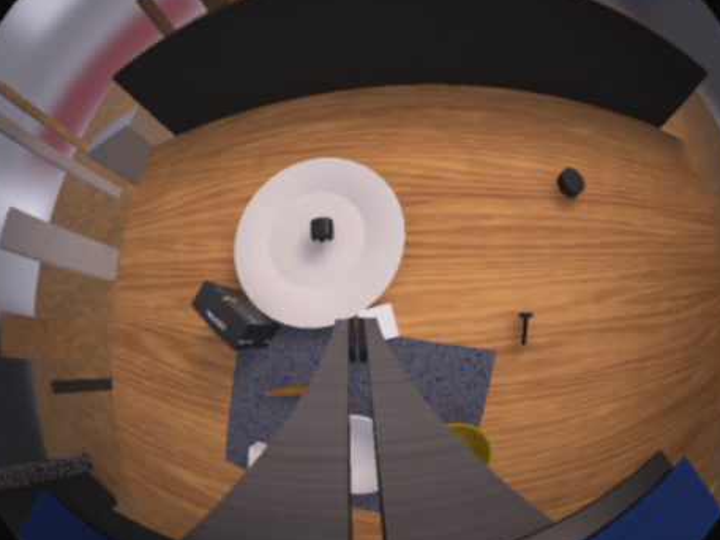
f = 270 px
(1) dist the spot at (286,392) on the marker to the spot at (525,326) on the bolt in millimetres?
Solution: Roughly 317mm
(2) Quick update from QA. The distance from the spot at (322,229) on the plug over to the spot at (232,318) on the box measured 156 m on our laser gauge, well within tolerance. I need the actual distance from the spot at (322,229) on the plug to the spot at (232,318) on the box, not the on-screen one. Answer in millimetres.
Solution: 156 m can't be right. It looks like about 156mm.
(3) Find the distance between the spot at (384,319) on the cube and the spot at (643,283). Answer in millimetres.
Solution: Roughly 445mm
